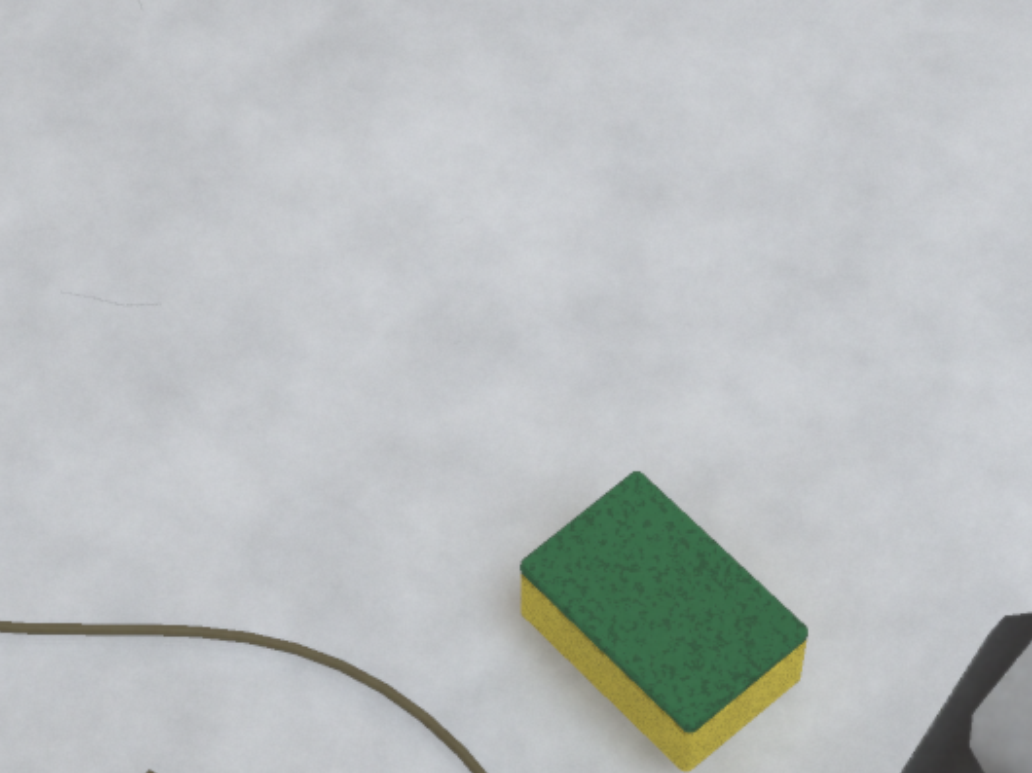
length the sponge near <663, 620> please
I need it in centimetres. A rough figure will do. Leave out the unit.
10
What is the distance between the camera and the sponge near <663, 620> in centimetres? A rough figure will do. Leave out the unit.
115
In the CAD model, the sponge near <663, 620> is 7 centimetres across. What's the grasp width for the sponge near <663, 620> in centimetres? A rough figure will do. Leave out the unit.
7
